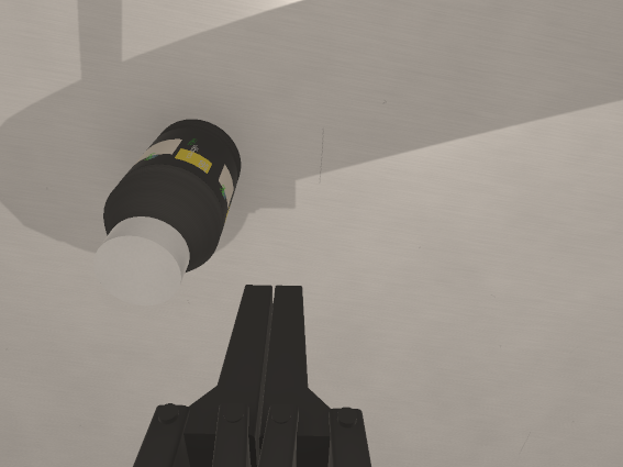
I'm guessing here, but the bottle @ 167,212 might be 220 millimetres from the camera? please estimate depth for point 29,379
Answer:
326 millimetres
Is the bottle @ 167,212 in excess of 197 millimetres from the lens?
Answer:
no
